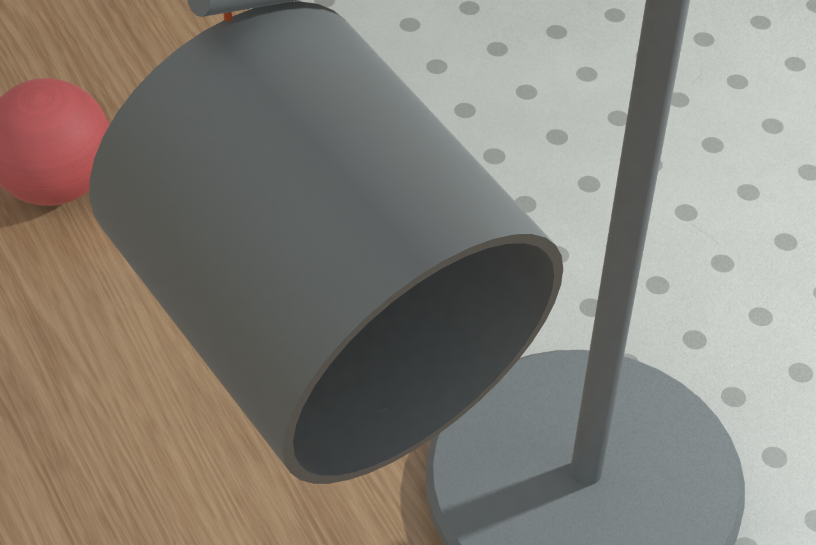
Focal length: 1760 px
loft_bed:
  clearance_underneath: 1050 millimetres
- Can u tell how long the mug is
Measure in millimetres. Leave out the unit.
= 124
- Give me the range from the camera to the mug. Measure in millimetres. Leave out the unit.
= 410
